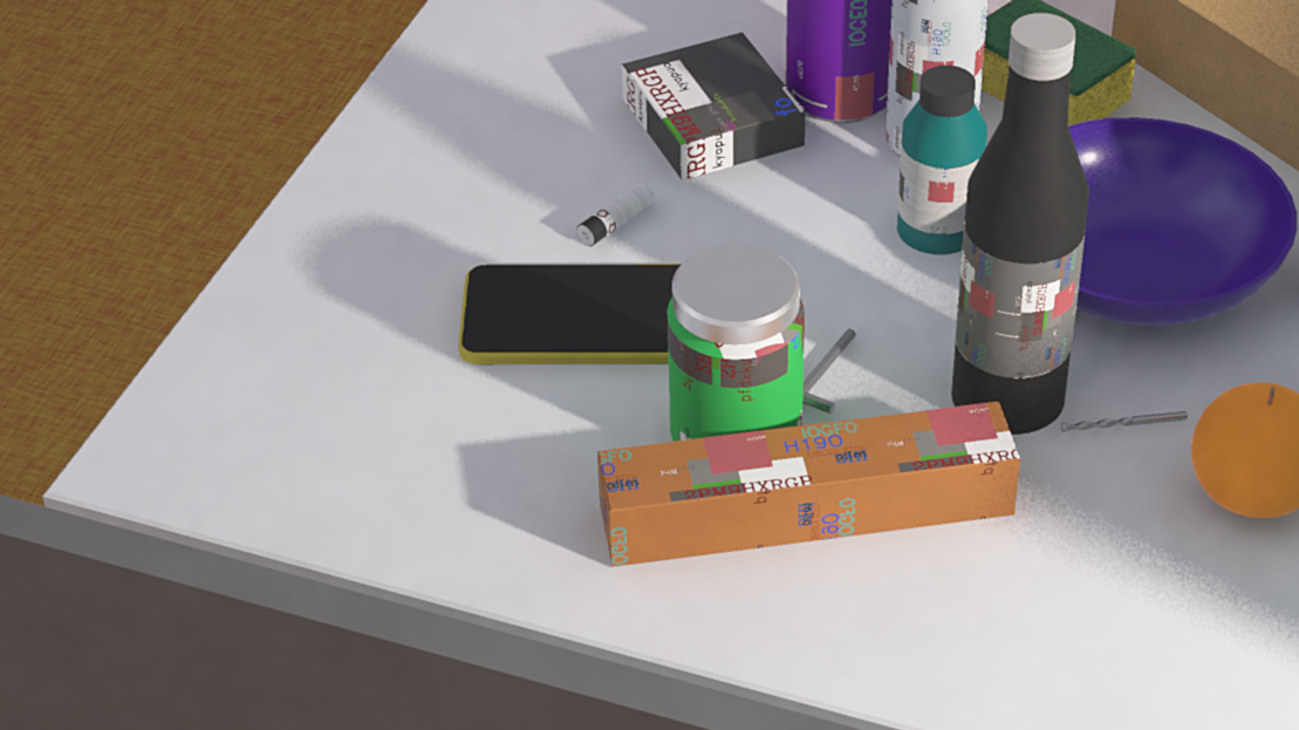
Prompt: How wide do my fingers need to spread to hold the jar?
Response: I'd put it at 0.07 metres.

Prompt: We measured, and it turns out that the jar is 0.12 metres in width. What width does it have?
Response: 0.12 metres

